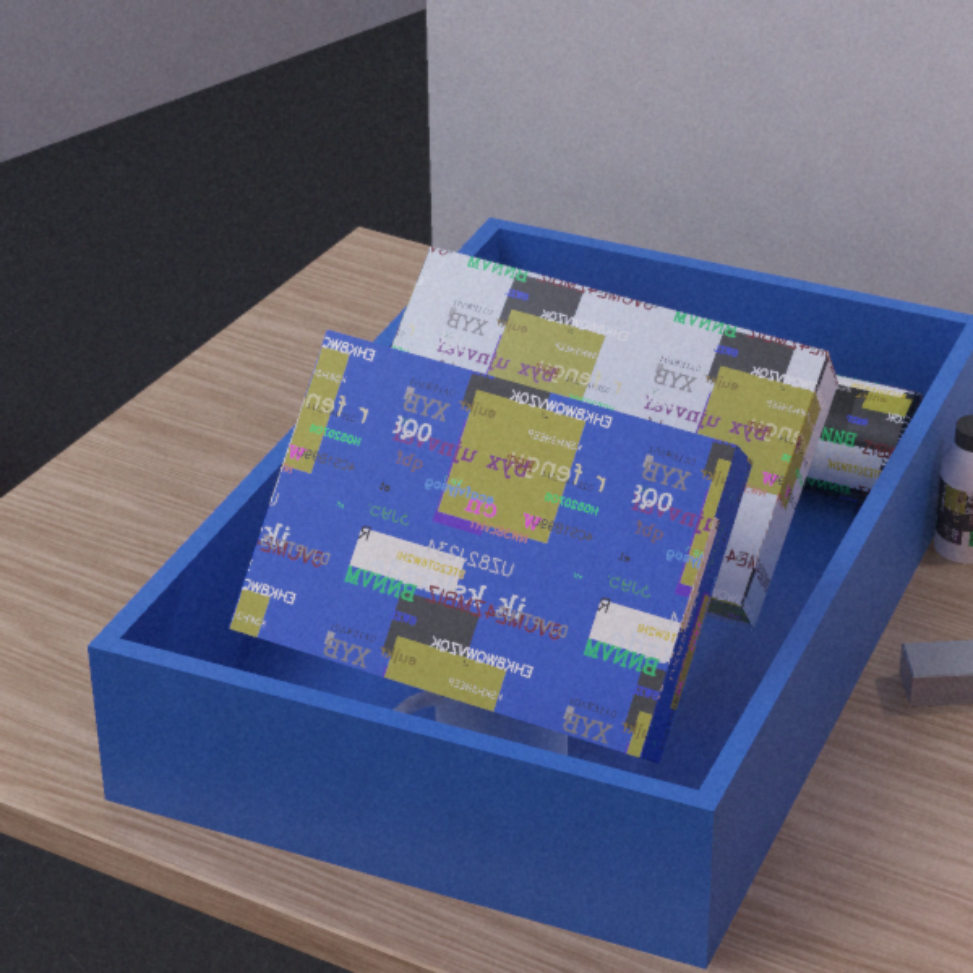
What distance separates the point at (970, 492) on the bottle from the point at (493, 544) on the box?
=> 43 centimetres.
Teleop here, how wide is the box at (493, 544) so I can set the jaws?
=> 19 centimetres.
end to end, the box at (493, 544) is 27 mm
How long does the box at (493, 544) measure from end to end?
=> 27 mm can't be right. It looks like about 27 centimetres.
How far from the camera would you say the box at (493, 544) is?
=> 160 centimetres.
